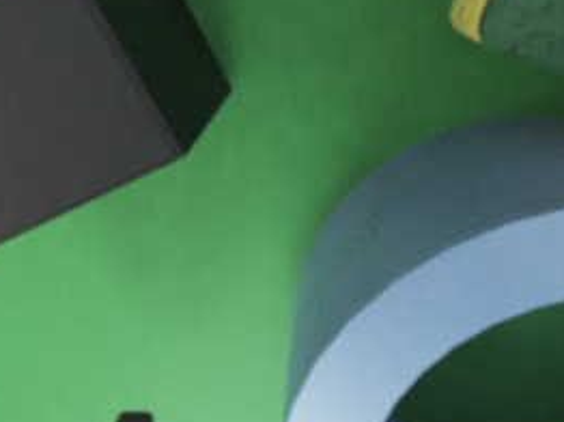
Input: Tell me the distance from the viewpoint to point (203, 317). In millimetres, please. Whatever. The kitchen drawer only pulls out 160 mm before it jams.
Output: approximately 149 mm
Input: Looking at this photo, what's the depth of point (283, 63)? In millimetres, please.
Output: approximately 124 mm
